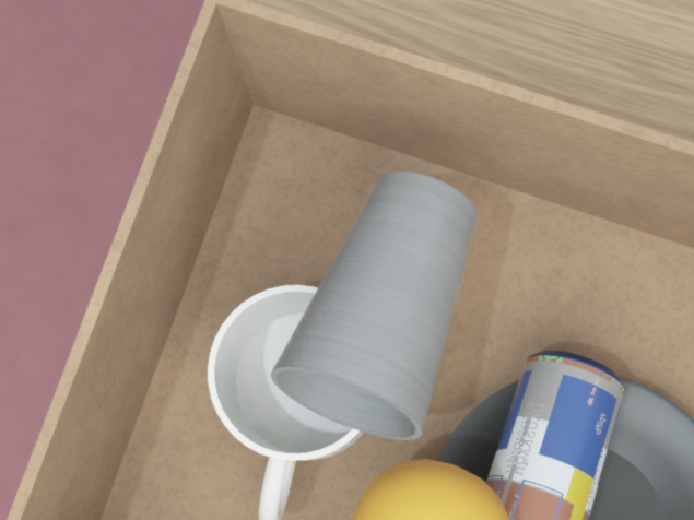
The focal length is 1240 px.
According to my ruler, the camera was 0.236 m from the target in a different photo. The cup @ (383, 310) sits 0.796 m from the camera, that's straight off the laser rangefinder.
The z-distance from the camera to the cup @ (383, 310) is 0.796 m.
